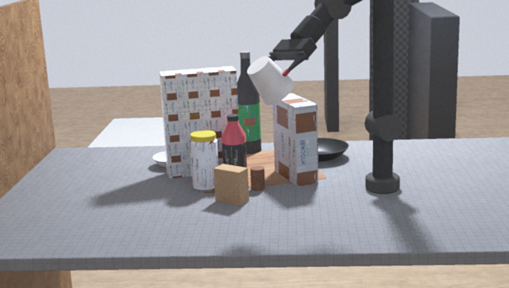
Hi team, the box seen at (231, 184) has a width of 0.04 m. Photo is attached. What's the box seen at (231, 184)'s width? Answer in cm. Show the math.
Actual size ≈ 4.0 cm (given)
There's nothing to calculate: the width is 4.0 cm.
